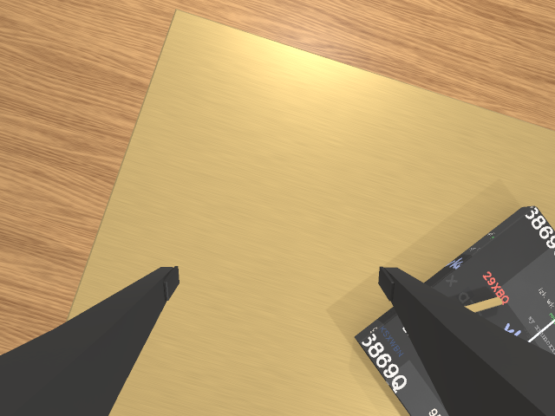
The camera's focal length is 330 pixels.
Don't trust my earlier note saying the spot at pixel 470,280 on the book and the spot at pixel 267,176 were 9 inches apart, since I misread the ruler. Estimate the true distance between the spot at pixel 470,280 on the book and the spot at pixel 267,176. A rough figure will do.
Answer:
about 7 inches
